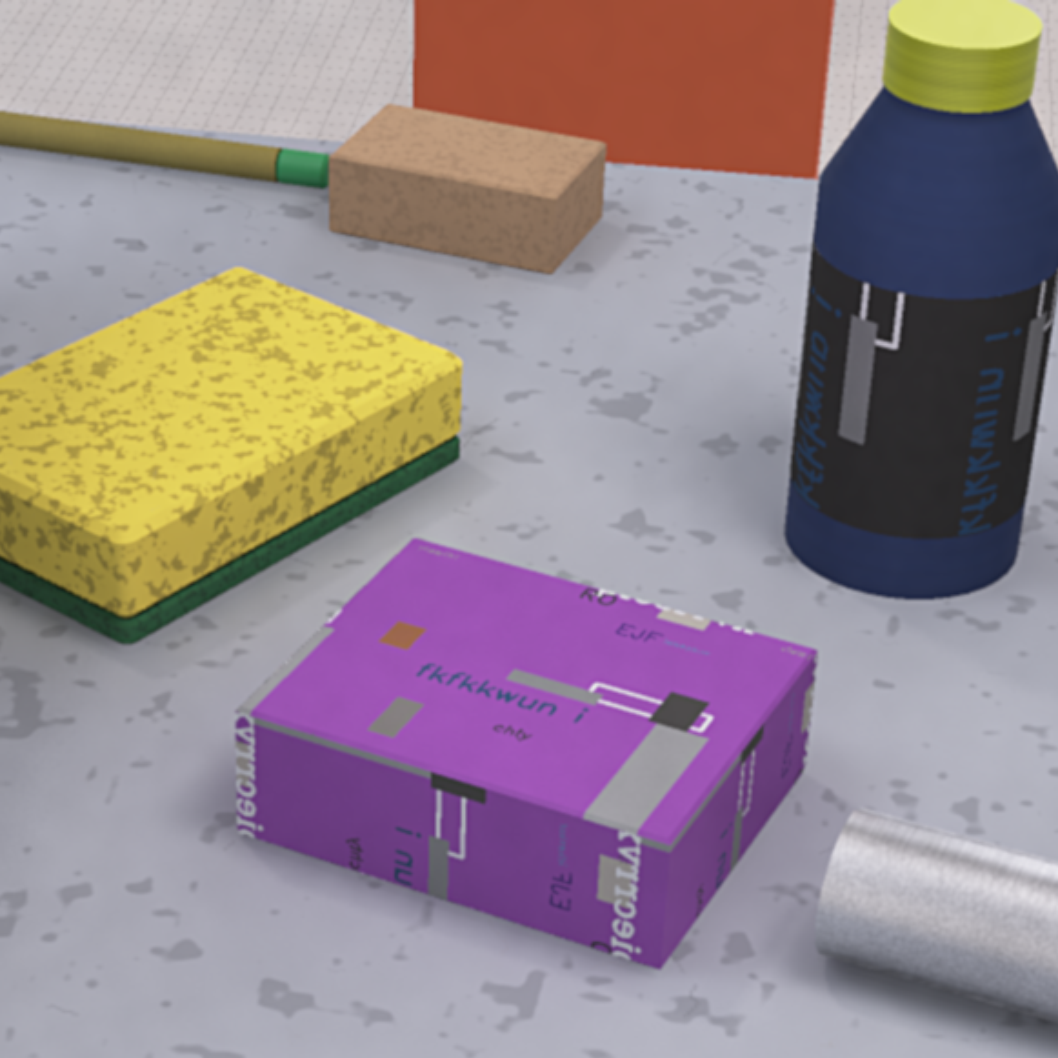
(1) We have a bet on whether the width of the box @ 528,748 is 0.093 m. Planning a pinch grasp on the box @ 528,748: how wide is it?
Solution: about 0.096 m
